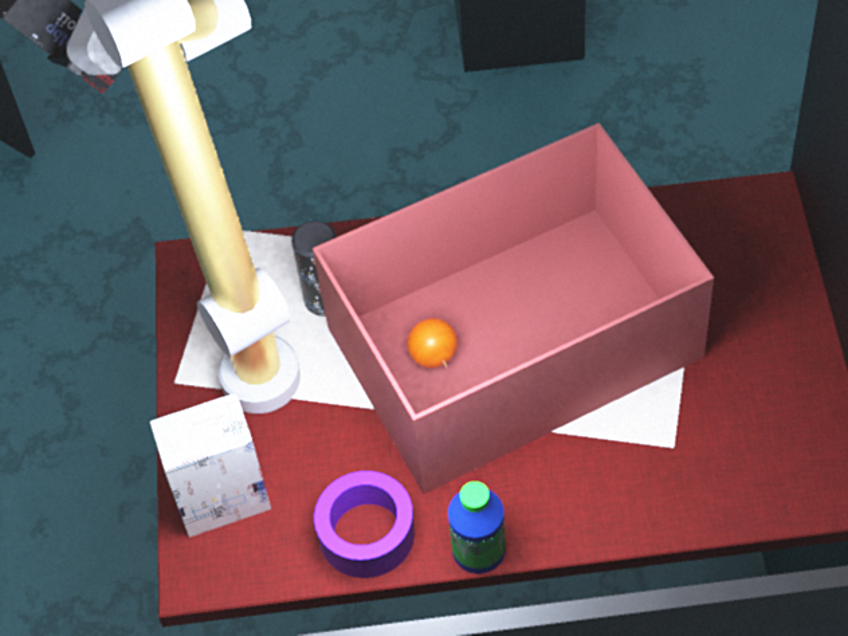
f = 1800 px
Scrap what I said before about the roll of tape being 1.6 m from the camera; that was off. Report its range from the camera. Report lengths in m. 2
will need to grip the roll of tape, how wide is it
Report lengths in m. 0.1
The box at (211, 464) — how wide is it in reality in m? 0.1
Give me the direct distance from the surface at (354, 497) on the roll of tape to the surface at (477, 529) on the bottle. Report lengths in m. 0.2
